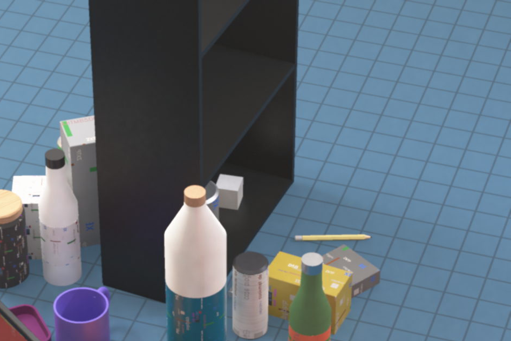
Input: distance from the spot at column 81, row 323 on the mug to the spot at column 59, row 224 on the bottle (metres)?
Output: around 0.19 m
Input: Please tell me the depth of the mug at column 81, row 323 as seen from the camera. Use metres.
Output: around 2.93 m
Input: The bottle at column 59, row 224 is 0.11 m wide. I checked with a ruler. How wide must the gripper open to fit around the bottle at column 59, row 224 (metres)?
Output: 0.11 m
